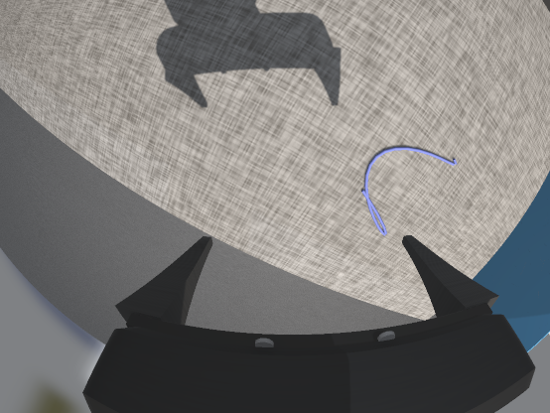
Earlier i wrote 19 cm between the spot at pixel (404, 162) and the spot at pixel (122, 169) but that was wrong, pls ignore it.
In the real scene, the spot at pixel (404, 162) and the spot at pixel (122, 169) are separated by 30 cm, point to point.
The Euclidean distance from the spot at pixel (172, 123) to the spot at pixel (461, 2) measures 32 cm.
